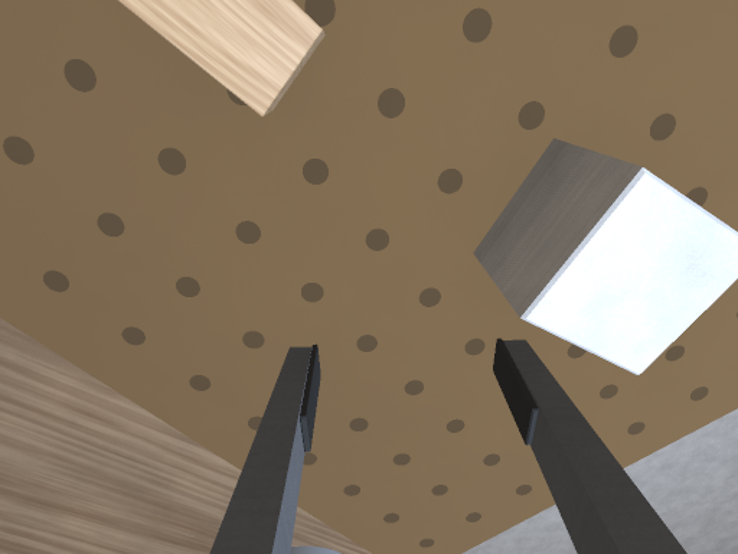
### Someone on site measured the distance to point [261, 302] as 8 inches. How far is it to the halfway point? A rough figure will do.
4 inches.

